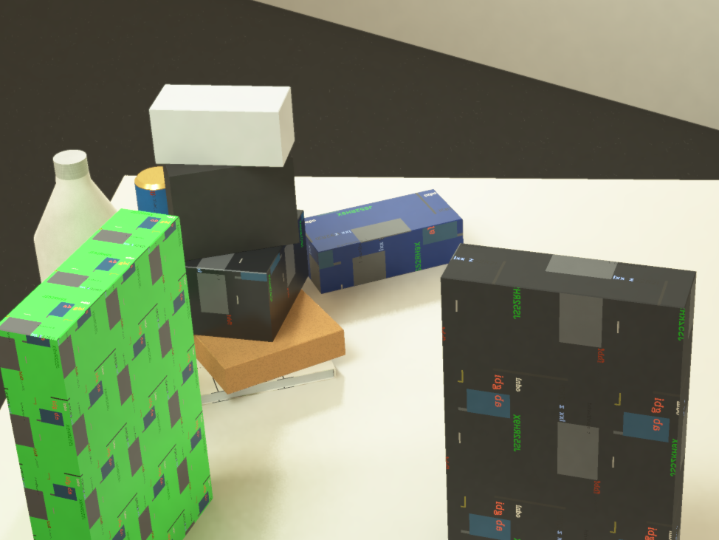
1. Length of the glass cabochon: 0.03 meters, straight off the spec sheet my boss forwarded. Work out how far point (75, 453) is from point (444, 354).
about 0.3 meters
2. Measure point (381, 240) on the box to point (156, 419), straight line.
about 0.5 meters
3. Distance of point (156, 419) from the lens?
about 1.4 meters
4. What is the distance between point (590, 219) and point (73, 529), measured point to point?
about 0.9 meters
